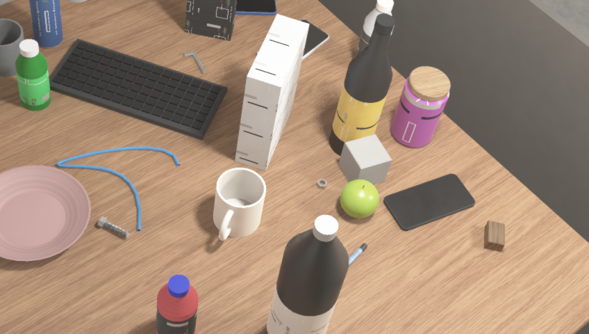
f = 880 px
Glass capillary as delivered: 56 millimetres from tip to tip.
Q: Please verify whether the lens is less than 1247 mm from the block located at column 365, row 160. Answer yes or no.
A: No.
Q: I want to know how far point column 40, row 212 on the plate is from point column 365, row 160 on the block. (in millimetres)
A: Roughly 545 mm.
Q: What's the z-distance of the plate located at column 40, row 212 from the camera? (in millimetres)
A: Roughly 1420 mm.
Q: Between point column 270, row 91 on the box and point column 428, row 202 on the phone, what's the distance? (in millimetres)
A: Roughly 360 mm.
